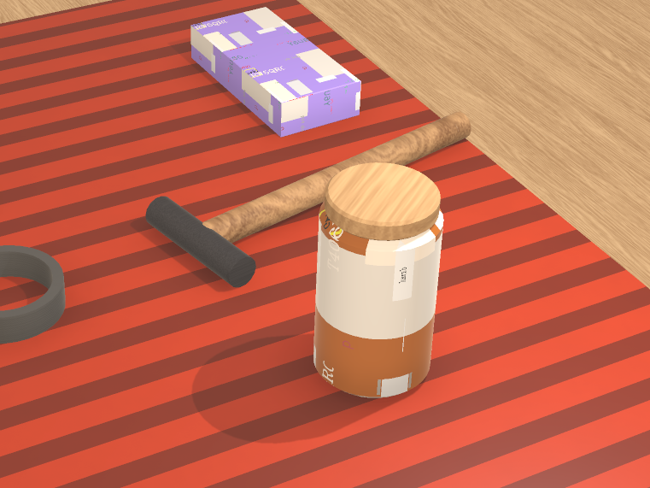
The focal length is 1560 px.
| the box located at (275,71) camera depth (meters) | 1.428 |
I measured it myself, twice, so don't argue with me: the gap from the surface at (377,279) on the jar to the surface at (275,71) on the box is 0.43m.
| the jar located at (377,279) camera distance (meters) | 1.041 |
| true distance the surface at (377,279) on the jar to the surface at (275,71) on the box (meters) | 0.43 |
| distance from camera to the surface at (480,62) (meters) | 3.348 |
